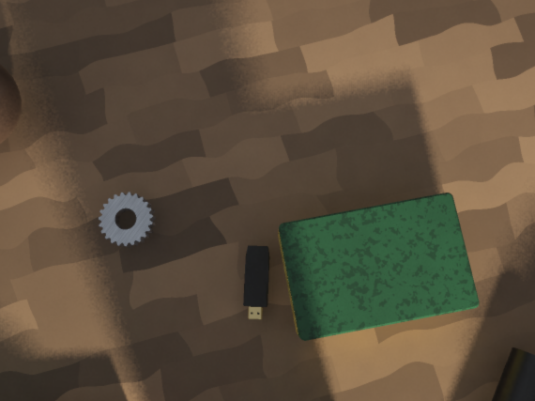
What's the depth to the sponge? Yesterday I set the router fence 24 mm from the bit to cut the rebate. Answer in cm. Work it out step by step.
Physical span ≈ 9.5 cm
Endpoints: (287, 283), (465, 249)
Span in the image = √((465 - 287)² + (283 - 249)²) = 181 px
Focal length ≈ 590 px
Depth = focal length · physical span / span in the image = 590 · 9.5 / 181 = 31.0 cm
